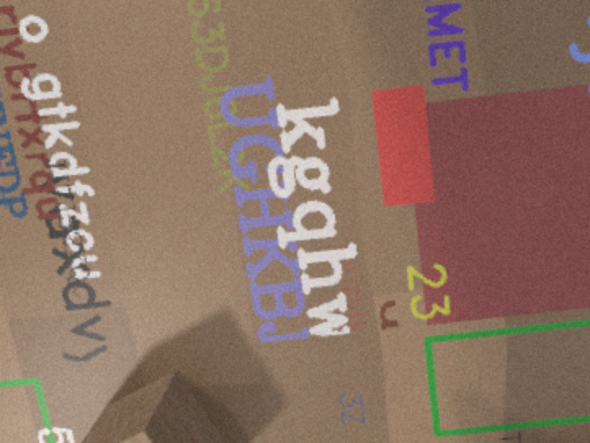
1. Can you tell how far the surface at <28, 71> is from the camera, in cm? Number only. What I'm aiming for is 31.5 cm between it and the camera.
25.1
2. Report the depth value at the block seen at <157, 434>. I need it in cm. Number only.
25
